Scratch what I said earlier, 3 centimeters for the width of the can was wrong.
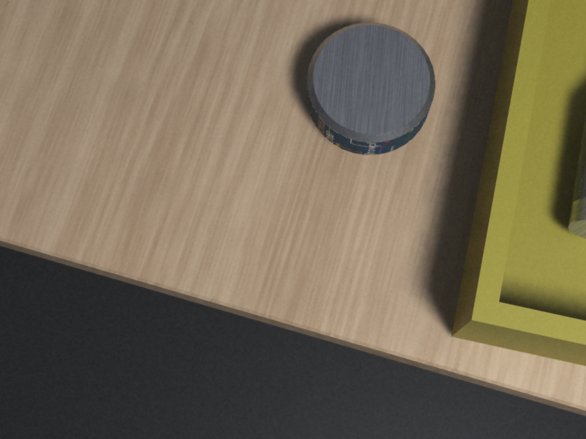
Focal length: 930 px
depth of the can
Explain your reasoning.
Actual size ~ 8.4 cm
Endpoints: (307, 89), (435, 89)
Size in pixels = 435 - 307 = 128 px
Depth = focal length * actual size / size in pixels = 930 * 8.4 / 128 = 61.0 cm
